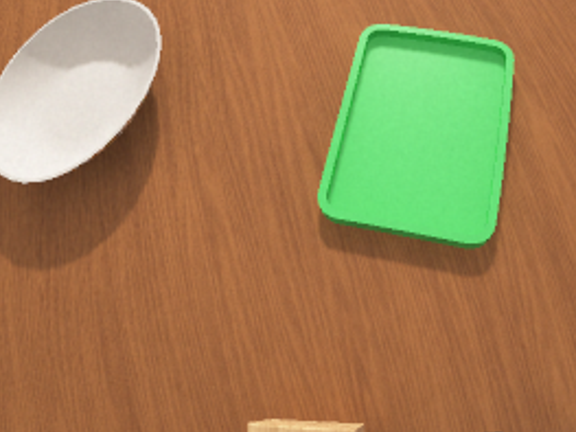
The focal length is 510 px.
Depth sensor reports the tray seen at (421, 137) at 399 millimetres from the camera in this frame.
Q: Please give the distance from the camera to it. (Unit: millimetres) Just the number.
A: 399
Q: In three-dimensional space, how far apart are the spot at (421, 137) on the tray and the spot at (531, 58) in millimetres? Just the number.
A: 136
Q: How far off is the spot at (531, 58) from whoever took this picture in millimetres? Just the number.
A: 407
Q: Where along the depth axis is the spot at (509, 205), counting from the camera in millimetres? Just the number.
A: 367
